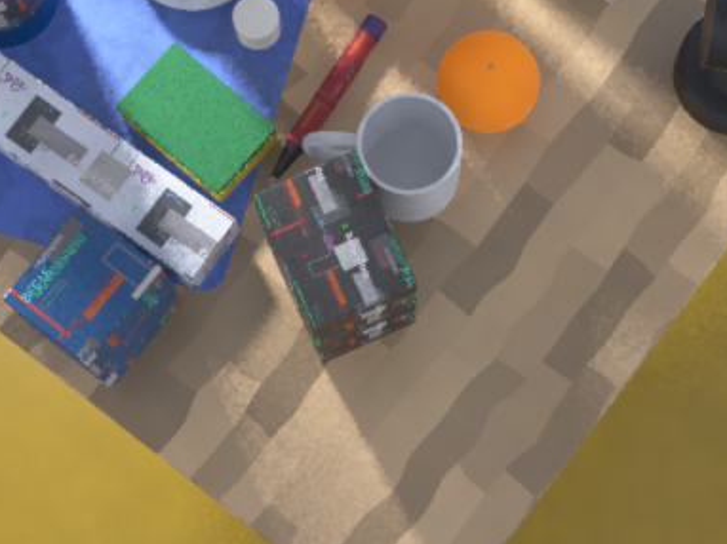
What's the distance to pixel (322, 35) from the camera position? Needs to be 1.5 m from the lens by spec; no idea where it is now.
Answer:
About 1.49 m.
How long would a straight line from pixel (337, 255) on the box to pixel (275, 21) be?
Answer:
Around 0.23 m.
